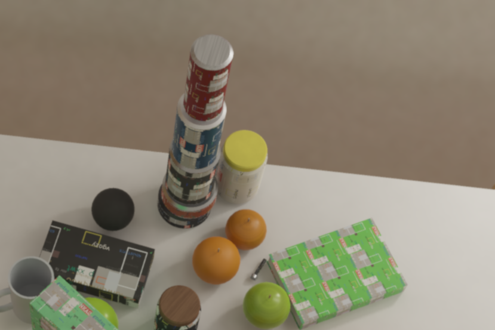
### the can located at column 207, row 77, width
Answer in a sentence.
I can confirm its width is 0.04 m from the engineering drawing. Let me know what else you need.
It's 0.04 m.

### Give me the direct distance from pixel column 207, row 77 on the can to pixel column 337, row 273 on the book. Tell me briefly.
Straight line: 0.36 m.

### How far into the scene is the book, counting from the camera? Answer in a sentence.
That's 1.38 m.

